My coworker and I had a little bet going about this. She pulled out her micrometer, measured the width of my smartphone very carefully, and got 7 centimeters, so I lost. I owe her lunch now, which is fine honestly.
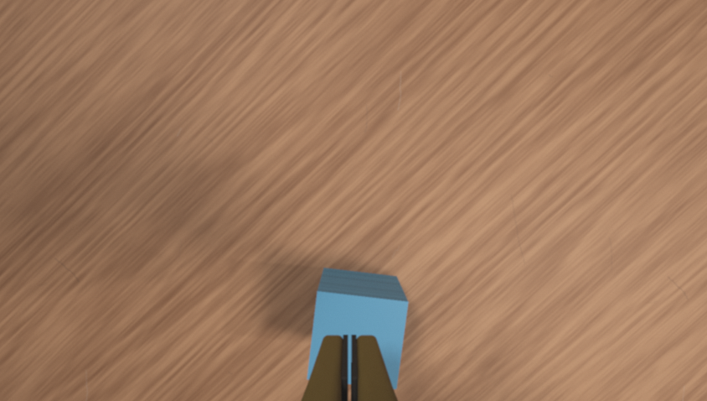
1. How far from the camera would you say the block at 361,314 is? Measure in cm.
17
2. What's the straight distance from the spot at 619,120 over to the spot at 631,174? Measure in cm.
3
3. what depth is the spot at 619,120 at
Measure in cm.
21
